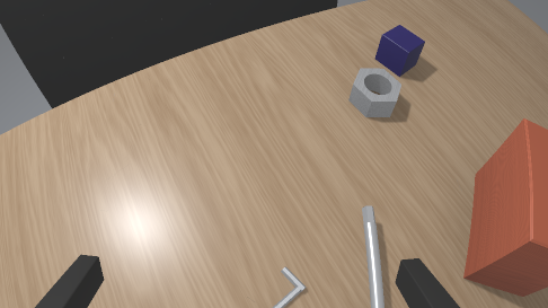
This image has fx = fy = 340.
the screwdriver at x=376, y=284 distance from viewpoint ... 15.5 centimetres
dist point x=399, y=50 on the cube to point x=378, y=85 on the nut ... 3.4 centimetres
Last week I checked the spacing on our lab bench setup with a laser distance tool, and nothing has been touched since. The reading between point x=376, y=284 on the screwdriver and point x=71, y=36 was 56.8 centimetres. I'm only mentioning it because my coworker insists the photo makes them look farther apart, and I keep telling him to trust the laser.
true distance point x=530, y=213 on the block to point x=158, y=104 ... 23.7 centimetres
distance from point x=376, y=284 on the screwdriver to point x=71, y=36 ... 56.8 centimetres
